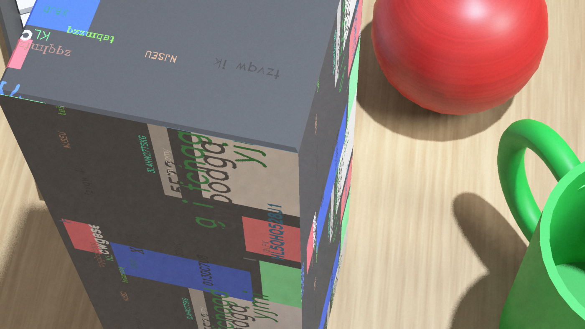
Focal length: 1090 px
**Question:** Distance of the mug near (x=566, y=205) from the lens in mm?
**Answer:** Looks like 367mm.

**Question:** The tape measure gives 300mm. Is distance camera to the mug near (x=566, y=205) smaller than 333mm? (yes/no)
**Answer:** Yes

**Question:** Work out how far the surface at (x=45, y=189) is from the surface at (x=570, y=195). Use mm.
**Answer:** 145mm

